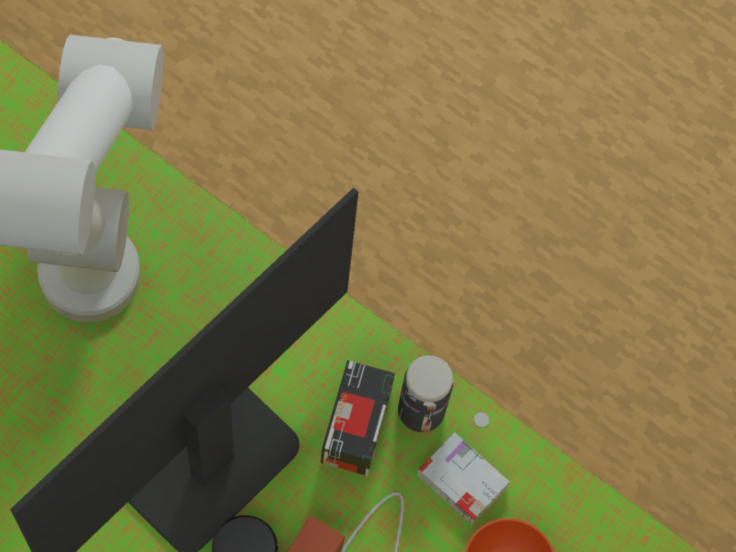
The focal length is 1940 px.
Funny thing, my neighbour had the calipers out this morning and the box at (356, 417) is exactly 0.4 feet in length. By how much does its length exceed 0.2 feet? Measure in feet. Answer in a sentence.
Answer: That comes to 0.2 feet.
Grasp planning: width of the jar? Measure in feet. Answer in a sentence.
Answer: For the jar, the width is 0.2 feet.
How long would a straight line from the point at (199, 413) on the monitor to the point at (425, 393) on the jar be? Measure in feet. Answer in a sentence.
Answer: The point at (199, 413) on the monitor and the point at (425, 393) on the jar are 0.9 feet apart.
